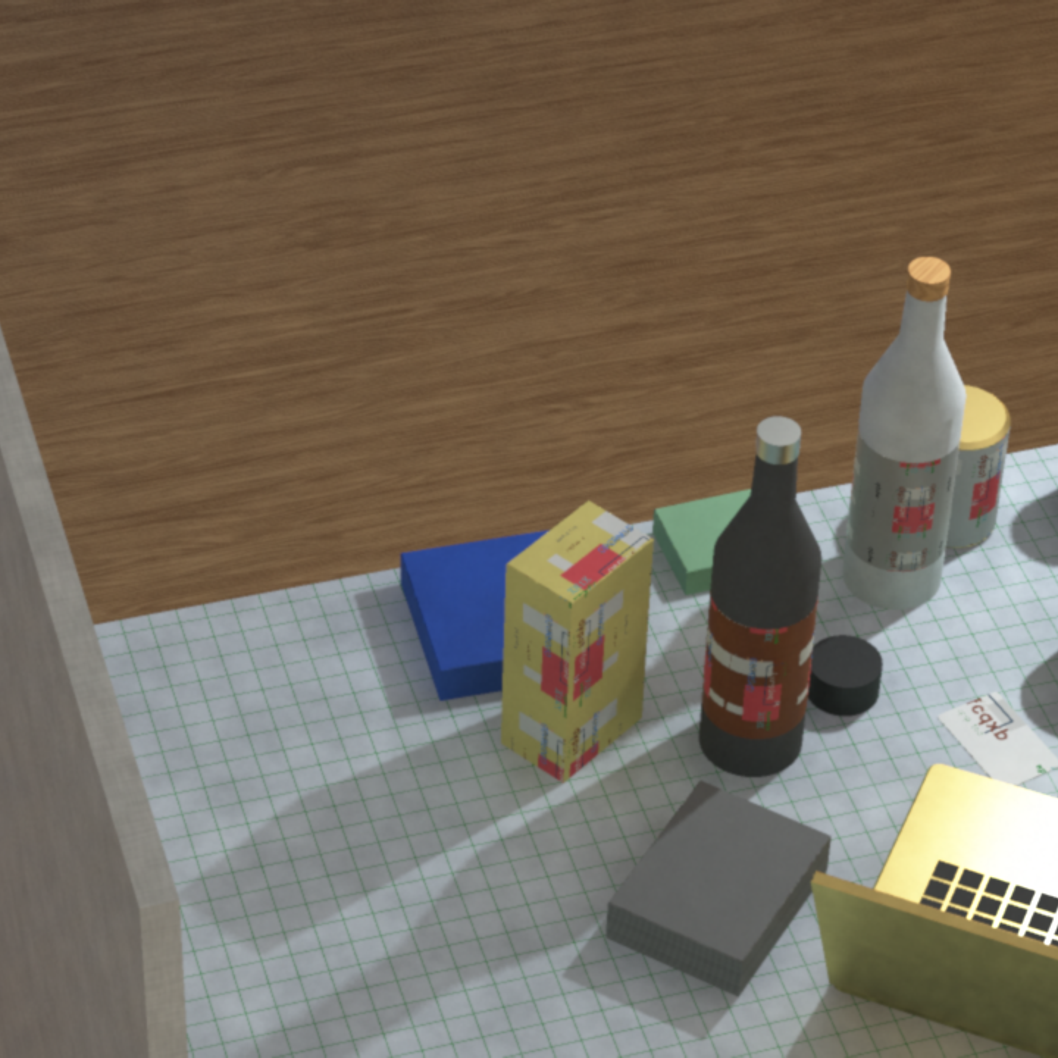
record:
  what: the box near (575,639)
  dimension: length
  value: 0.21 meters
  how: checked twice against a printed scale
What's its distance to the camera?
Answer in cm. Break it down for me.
True span ≈ 21.0 cm (from the question)
Endpoints: (565, 781), (582, 505)
Span in pixels = √((582 - 565)² + (781 - 505)²) = 277 px
Focal length ≈ 3860 px
Depth = focal length · true span / span in pixels = 3860 · 21.0 / 277 = 292.6 cm
